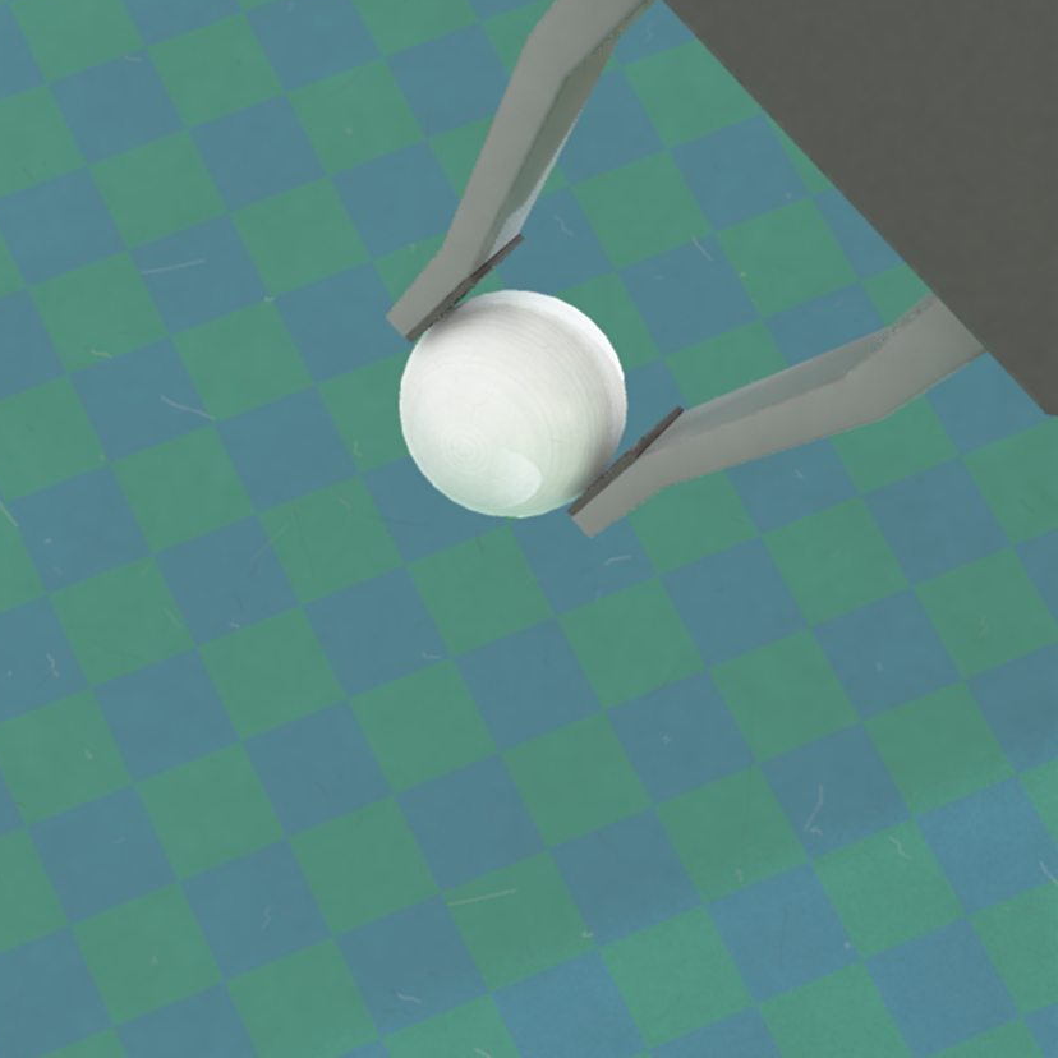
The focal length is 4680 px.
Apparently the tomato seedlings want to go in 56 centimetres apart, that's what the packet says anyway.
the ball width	4.2 centimetres
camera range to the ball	86.3 centimetres
